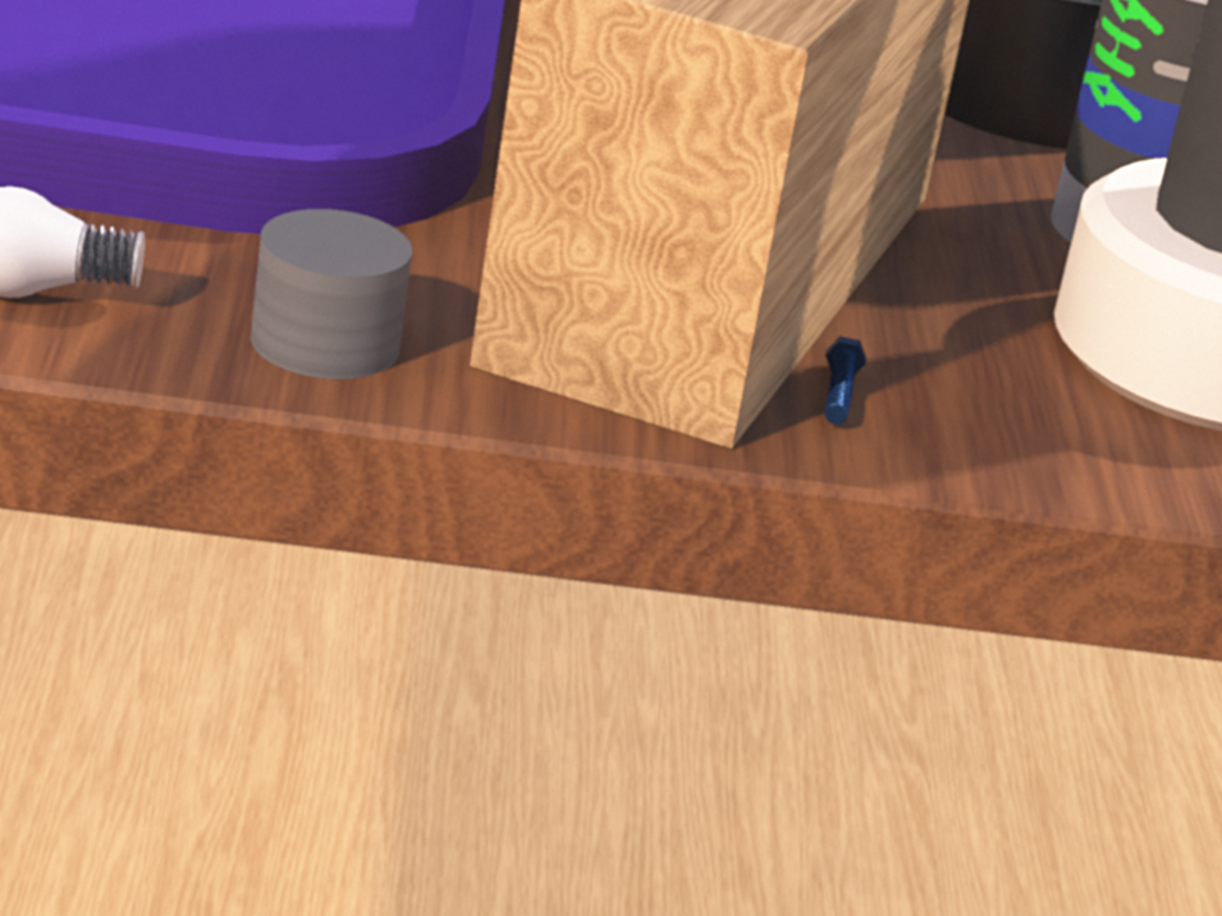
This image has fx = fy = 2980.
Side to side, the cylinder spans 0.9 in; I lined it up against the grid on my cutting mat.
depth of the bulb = 18.3 in
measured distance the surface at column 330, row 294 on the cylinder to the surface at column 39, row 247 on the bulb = 1.8 in
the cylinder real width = 0.9 in
